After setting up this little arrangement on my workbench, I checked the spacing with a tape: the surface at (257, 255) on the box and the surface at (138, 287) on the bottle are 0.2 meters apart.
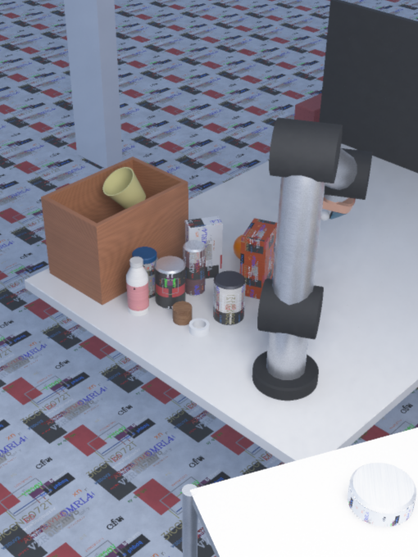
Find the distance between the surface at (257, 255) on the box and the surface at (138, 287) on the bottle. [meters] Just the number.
0.2
